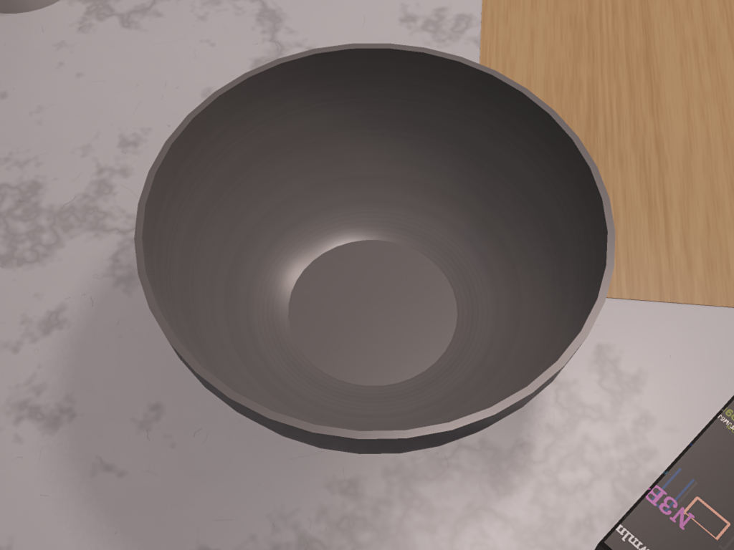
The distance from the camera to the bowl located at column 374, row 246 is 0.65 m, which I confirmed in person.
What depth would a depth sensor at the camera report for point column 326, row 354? Depth: 0.611 m.
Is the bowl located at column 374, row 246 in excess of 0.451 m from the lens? Yes.
